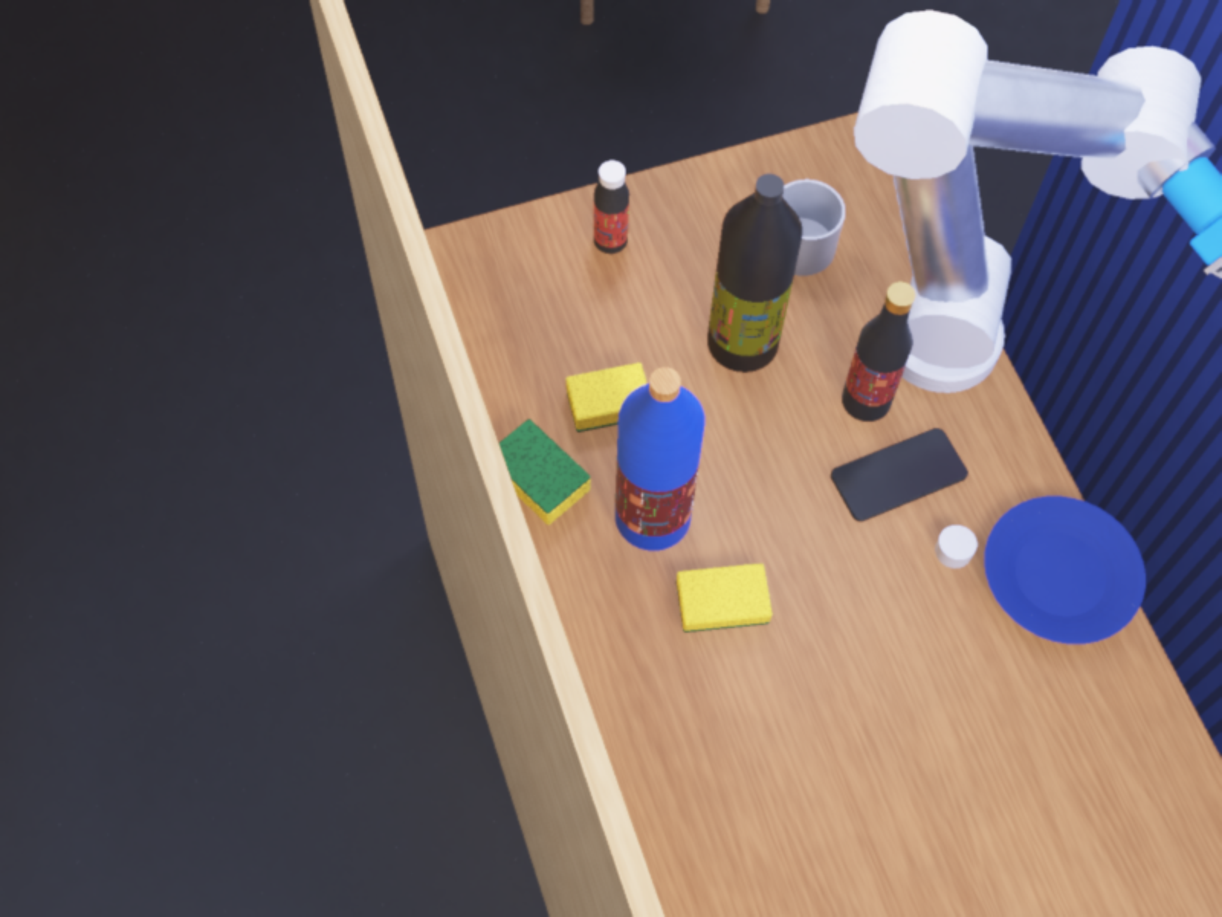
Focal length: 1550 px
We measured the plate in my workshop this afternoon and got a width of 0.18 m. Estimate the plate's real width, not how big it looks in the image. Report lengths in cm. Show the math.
Real span ≈ 18.0 cm, as given
So the width is 18.0 cm.
